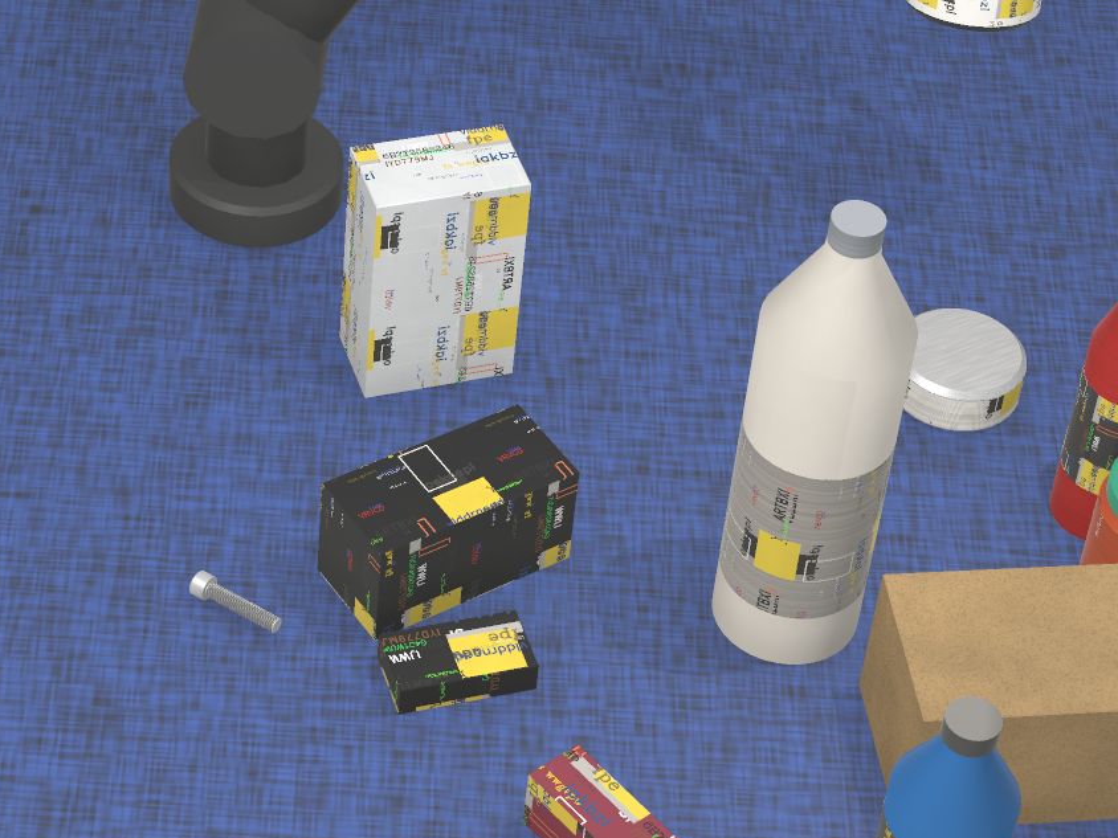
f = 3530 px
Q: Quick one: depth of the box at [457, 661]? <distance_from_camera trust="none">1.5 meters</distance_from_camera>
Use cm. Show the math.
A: Real size ≈ 8.7 cm
Opposite edges: (385, 674), (531, 648)
Size in pixels = √((531 - 385)² + (674 - 648)²) = 148 px
Depth = focal length × real size / size in pixels = 3530 × 8.7 / 148 = 207.5 cm
